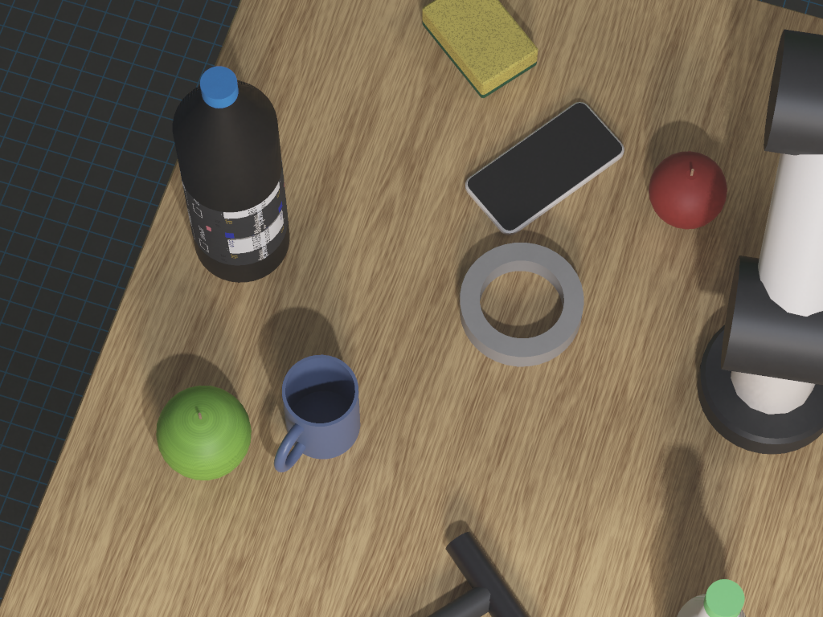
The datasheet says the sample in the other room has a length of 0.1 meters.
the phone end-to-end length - 0.14 meters
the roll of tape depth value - 2.32 meters
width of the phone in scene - 0.07 meters
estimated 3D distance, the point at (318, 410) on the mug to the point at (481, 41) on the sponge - 0.39 meters
